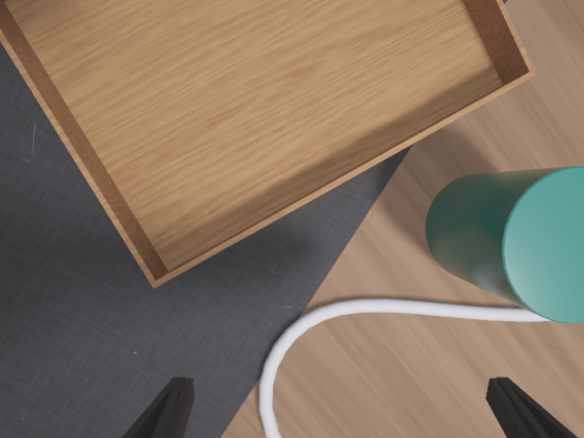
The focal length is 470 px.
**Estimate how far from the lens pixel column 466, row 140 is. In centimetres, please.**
Approximately 21.9cm.

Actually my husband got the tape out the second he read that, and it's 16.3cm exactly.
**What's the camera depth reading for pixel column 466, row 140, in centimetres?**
You said it's 16.3cm.

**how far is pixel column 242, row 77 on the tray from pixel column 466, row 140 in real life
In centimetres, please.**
Straight line: 8cm.

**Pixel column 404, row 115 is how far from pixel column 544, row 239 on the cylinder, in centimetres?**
I get 6.8cm.

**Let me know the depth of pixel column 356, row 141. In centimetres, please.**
That's 15.9cm.

